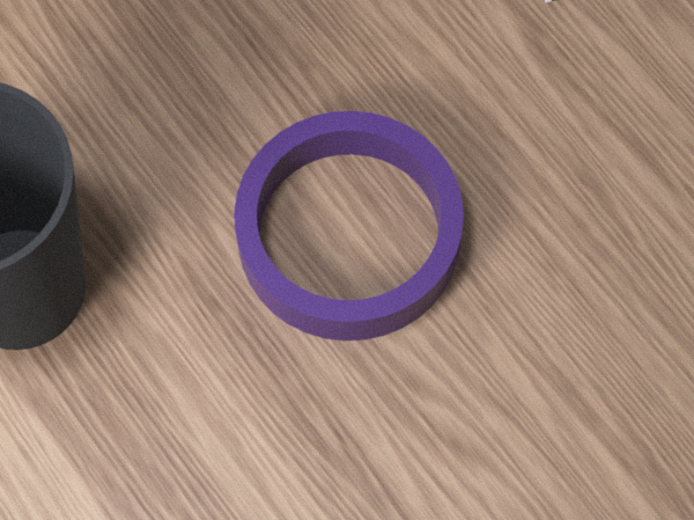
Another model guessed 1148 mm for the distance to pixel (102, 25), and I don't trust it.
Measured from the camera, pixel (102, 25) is 791 mm away.
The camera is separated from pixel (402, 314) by 721 mm.
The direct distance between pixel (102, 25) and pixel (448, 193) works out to 179 mm.
